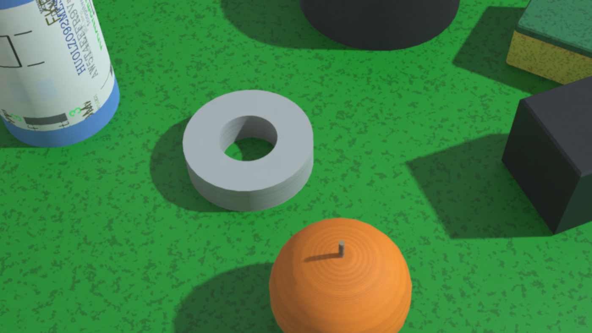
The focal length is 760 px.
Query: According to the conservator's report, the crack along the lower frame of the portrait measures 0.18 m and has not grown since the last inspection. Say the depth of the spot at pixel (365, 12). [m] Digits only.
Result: 0.45
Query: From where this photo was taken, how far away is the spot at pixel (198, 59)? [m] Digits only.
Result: 0.48
